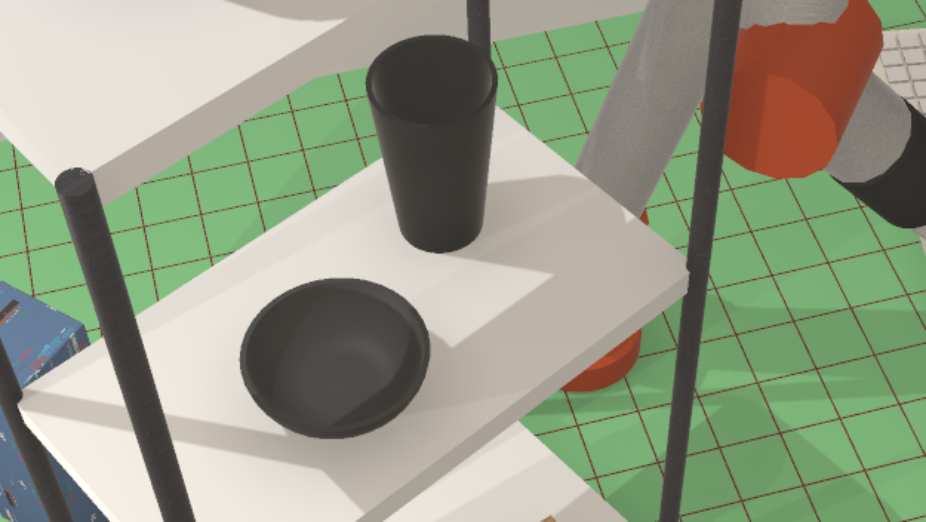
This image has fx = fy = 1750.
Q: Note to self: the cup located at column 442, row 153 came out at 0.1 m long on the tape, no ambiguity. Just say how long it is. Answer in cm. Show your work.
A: Actual size ~ 10.0 cm (given)
Answer: 10.0 cm
